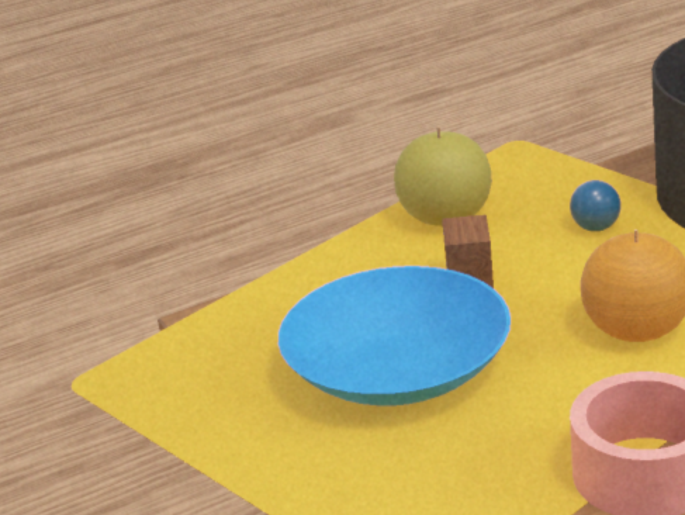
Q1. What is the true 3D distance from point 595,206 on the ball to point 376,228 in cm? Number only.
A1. 19.4

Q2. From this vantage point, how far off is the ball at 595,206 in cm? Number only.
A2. 130.3

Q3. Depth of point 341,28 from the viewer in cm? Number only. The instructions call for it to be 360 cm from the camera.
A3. 343

